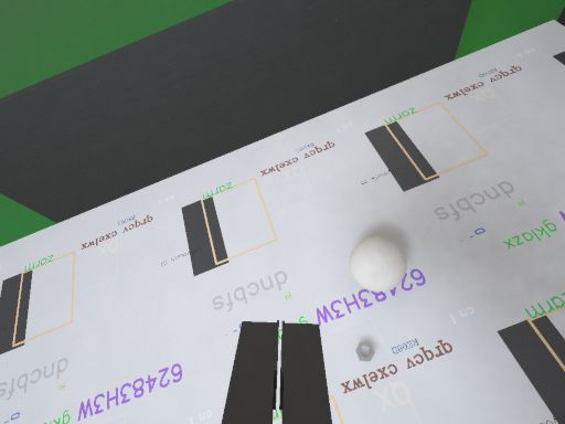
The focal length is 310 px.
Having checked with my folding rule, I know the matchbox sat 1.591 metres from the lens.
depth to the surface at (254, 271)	0.442 metres
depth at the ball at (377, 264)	0.346 metres
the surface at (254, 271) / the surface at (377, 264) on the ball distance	0.177 metres
